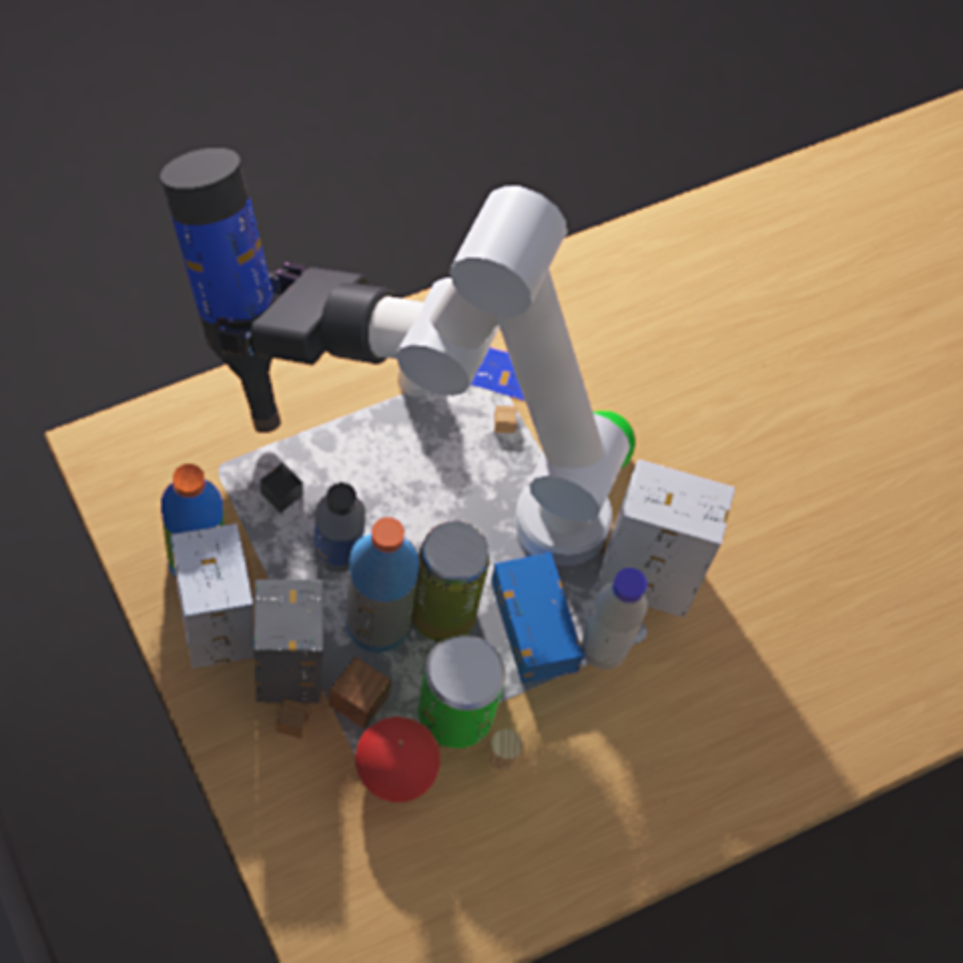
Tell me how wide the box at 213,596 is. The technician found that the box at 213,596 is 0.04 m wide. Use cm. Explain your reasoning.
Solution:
True size = 4.0 cm (your figure)
There's nothing to calculate: the width is 4.0 cm.
